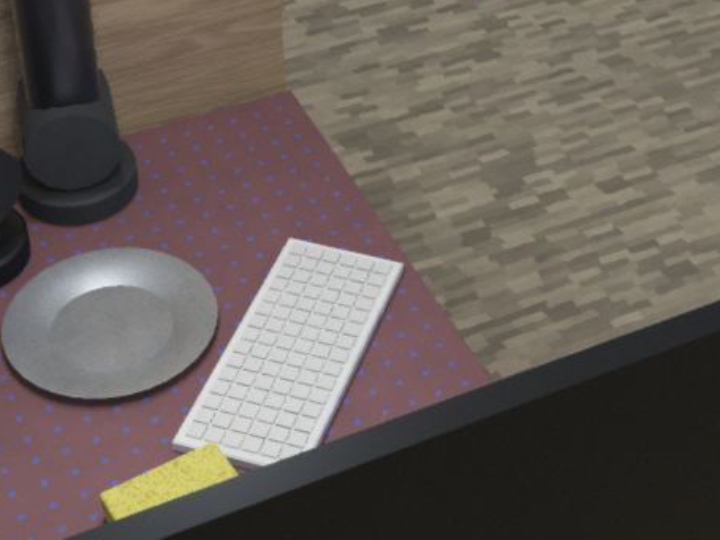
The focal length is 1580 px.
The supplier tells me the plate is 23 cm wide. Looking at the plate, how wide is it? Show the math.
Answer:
Real size = 23.0 cm (as stated)
No estimate is needed, so the answer is 23.0 cm.
